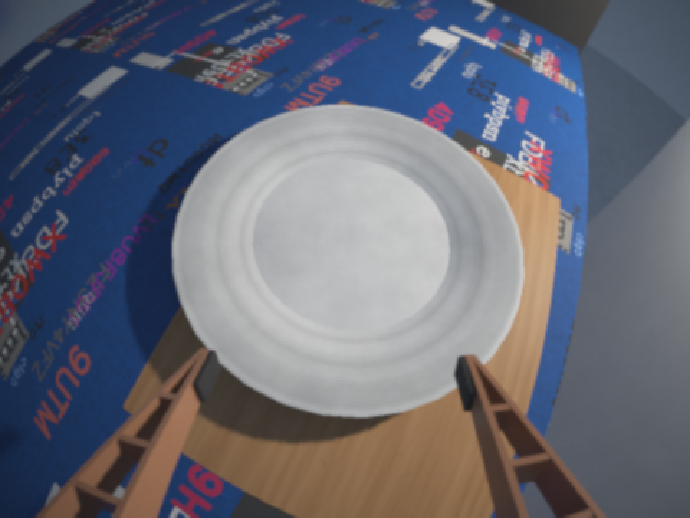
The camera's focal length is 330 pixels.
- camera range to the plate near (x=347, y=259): 8.2 inches.
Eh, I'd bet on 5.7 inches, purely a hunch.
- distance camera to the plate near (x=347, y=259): 8.2 inches.
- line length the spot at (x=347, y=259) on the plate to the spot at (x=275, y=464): 5.1 inches.
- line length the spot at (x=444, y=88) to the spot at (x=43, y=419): 18.3 inches.
